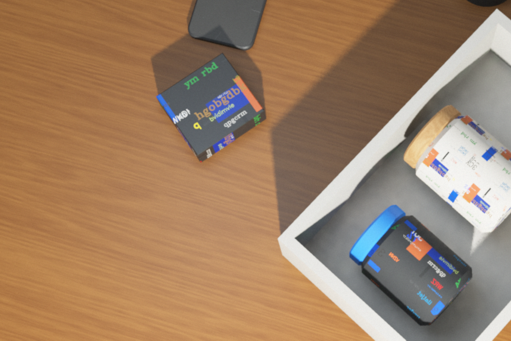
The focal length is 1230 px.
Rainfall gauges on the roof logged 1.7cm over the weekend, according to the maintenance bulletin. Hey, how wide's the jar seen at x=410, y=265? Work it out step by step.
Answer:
Distance from the camera ≈ 111.3 cm
Opposite edges: (384, 293), (435, 235)
Size in the image = √((435 - 384)² + (293 - 235)²) = 77 px
Physical size = distance from the camera × size in the image / focal length = 111.3 × 77 / 1230 = 7.0 cm
